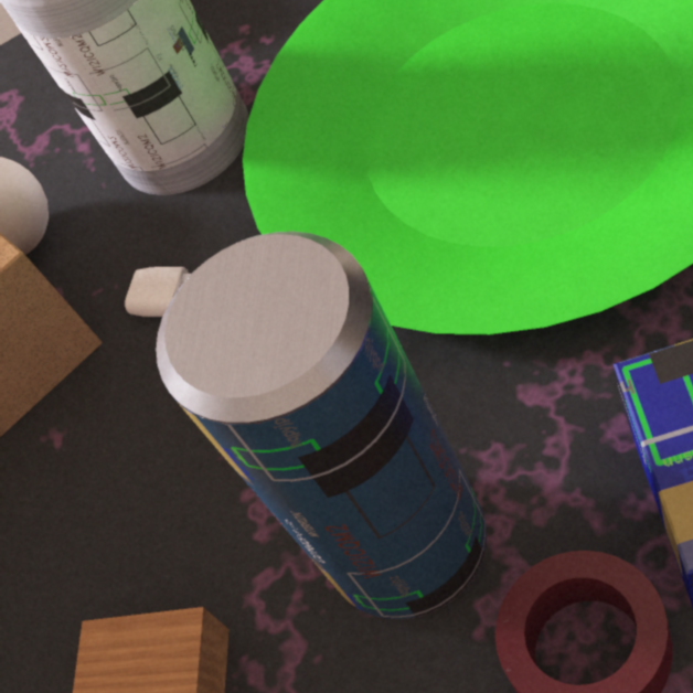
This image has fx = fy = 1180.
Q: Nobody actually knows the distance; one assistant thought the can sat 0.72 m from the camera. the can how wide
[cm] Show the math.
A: Depth ≈ 29.6 cm
Edges: (239, 475), (419, 385)
Apparent span = sqrt((419 - 239)^2 + (475 - 385)^2) = 201 px
Actual span = depth * apparent span / focal length = 29.6 * 201 / 1180 = 5.0 cm
